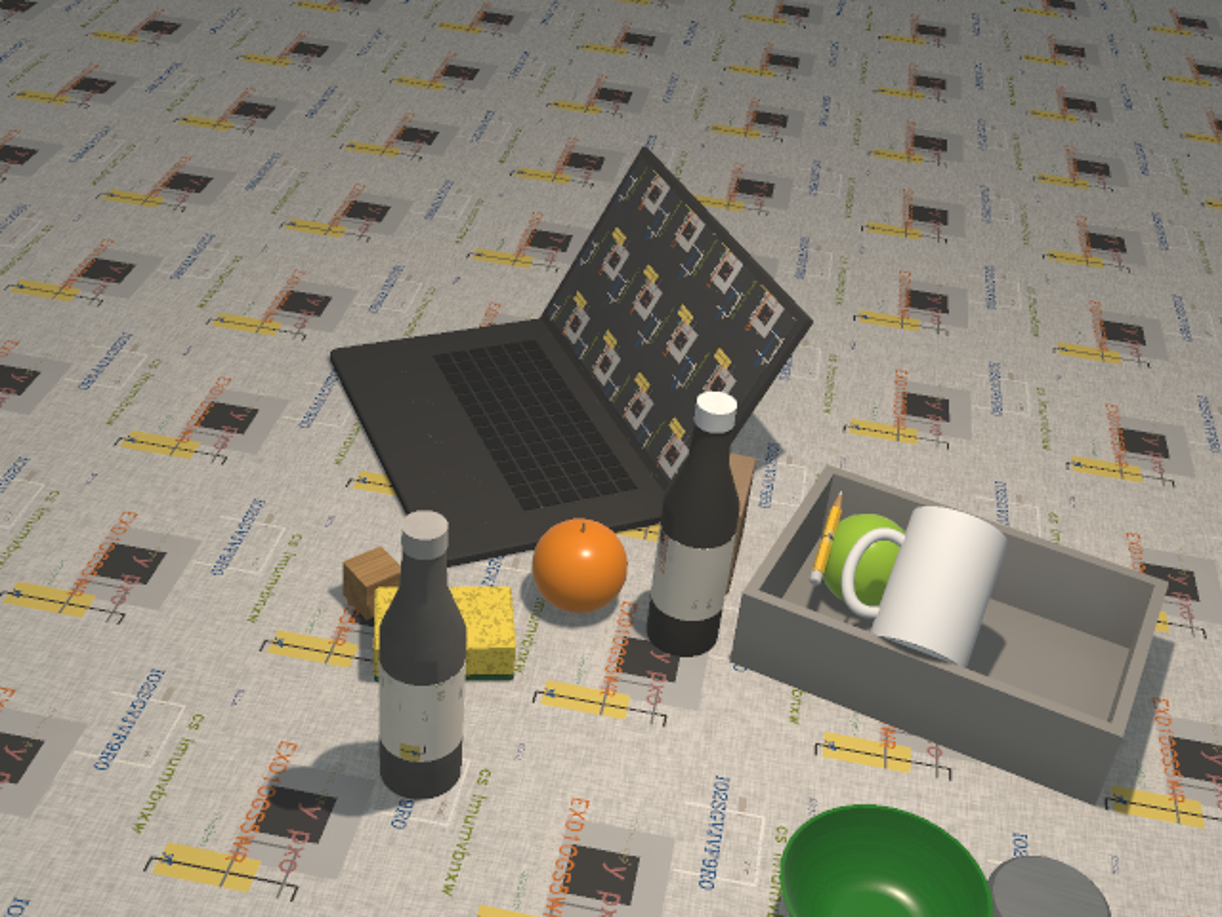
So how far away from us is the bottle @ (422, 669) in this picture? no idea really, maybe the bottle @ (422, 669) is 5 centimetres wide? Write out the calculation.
True span ≈ 5.8 cm
Edges: (379, 655), (464, 655)
Span in the image = 464 − 379 = 85 px
Focal length ≈ 1540 px
Distance from the camera = focal length × true span / span in the image = 1540 × 5.8 / 85 = 105.1 cm
